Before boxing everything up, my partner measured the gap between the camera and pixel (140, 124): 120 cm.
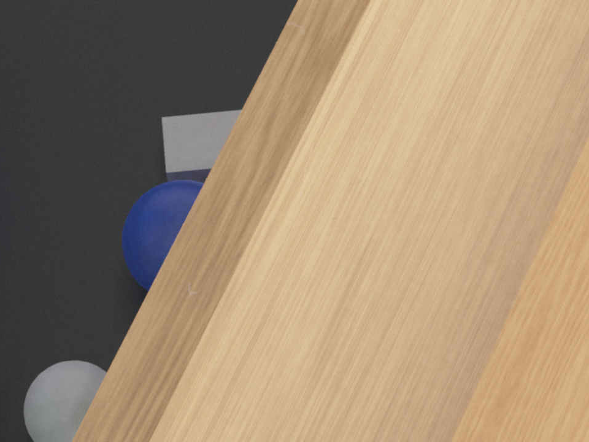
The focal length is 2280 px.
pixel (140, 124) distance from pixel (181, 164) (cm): 4.3
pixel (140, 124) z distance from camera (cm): 120
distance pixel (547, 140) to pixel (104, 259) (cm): 48.4
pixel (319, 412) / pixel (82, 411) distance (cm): 13.2
